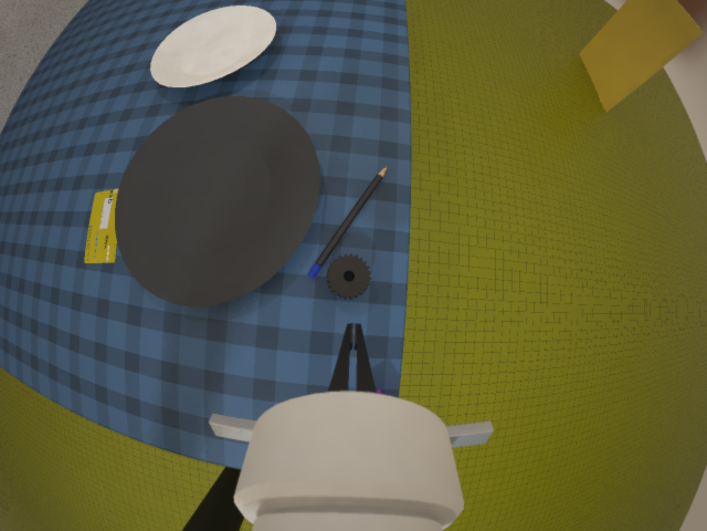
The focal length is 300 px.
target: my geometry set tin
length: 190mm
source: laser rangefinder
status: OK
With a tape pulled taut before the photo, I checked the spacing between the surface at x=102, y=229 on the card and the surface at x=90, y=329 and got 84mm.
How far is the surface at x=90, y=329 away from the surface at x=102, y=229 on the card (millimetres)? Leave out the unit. 84
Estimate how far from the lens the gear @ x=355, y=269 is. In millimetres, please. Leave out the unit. 182
